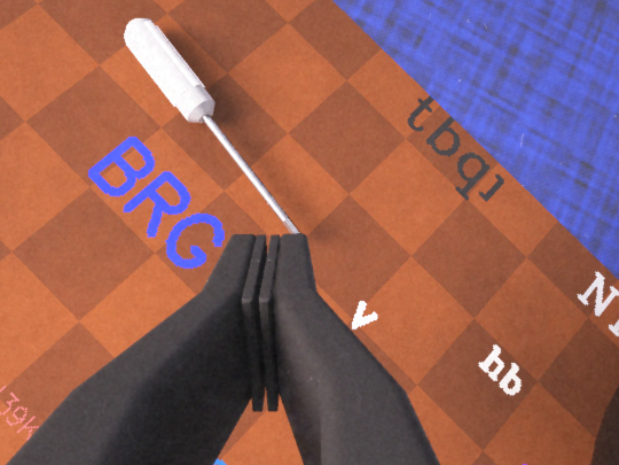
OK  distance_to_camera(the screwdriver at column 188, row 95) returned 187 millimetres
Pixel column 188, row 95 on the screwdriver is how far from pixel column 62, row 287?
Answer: 83 millimetres
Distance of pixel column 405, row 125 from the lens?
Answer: 210 millimetres
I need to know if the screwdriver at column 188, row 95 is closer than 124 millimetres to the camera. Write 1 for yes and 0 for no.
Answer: 0
